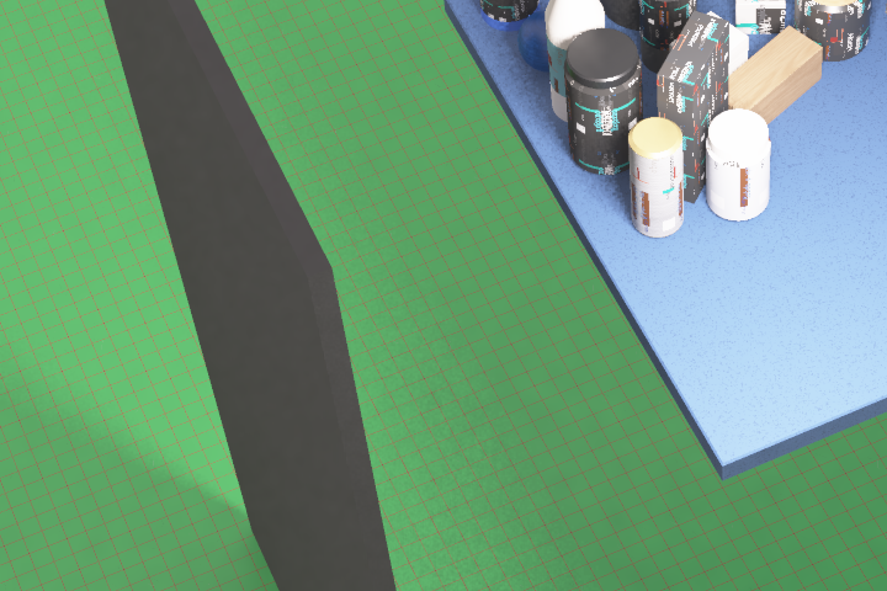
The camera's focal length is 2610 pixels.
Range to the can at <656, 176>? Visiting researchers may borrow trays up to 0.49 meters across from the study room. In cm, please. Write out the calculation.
True size ≈ 5.2 cm
Endpoints: (629, 178), (682, 176)
Size in pixels = √((682 − 629)² + (178 − 176)²) = 53 px
Distance from the camera = focal length × true size ÷ size in pixels = 2610 × 5.2 ÷ 53 = 256.1 cm
